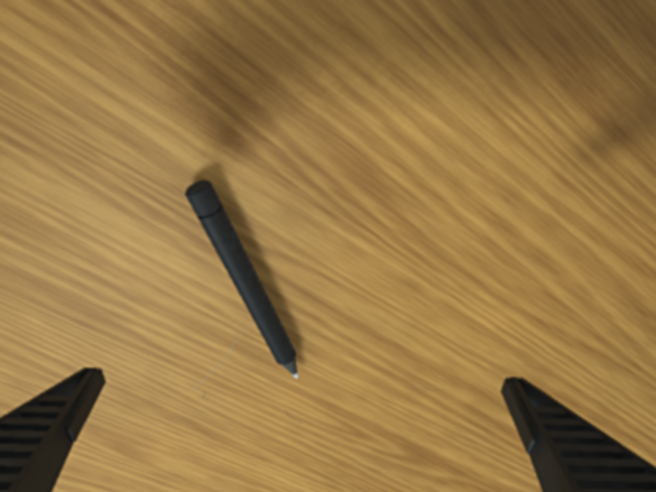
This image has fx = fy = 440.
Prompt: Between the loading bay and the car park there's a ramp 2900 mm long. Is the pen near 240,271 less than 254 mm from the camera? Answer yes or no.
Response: Yes

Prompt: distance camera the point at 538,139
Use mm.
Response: 146

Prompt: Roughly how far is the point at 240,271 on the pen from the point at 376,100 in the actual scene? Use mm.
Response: 76

